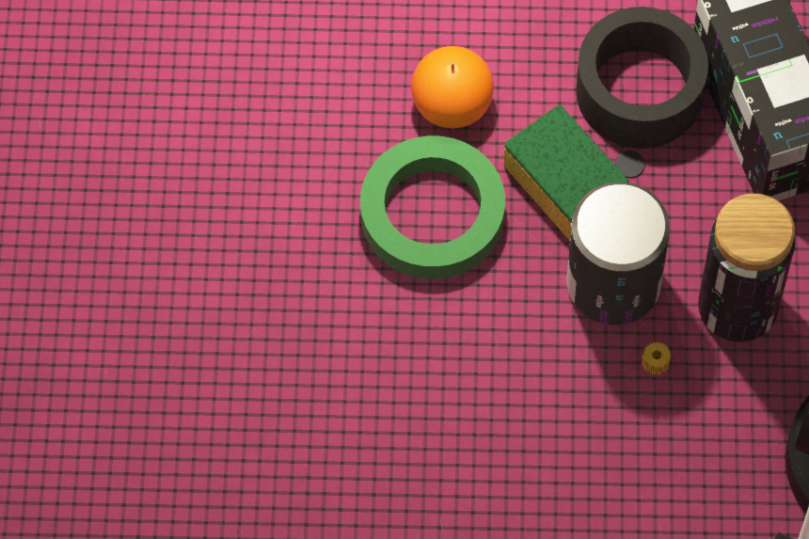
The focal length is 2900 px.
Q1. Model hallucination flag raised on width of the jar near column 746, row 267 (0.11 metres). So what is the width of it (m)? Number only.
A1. 0.06

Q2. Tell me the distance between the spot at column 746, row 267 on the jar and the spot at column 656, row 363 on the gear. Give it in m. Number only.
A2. 0.14

